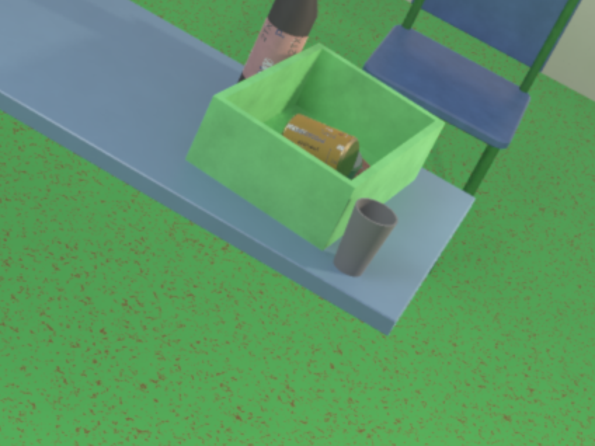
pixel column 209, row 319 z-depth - 12.3 ft
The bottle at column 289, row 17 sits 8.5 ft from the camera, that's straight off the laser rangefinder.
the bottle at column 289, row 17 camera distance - 8.5 ft
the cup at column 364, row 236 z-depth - 7.6 ft
